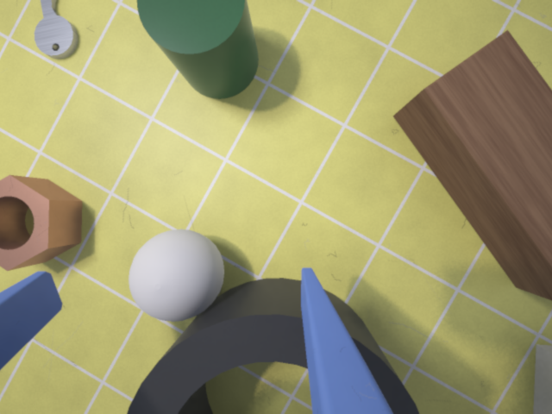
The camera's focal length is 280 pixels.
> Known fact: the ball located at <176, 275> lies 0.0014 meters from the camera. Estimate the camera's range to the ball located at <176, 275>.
Roughly 0.106 meters. The 0.0014 meters figure must have the wrong number or unit.
